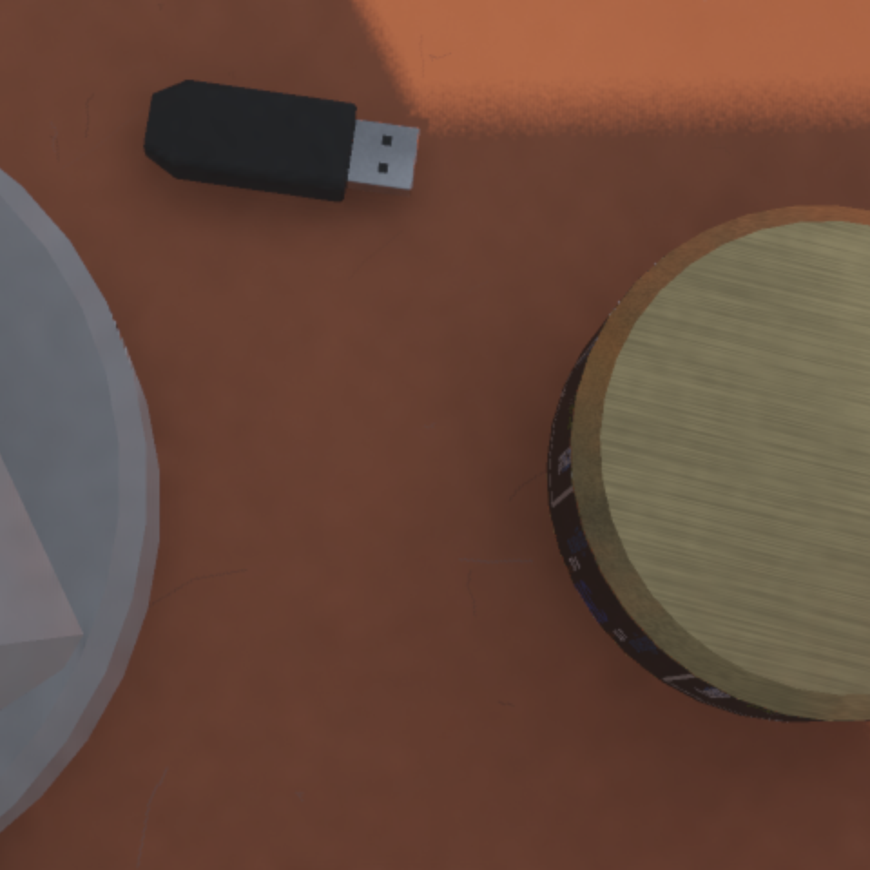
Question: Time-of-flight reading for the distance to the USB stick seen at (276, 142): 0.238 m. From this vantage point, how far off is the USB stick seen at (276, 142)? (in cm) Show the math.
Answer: Depth: about 23.8 cm (your figure)
Answer: 23.8 cm
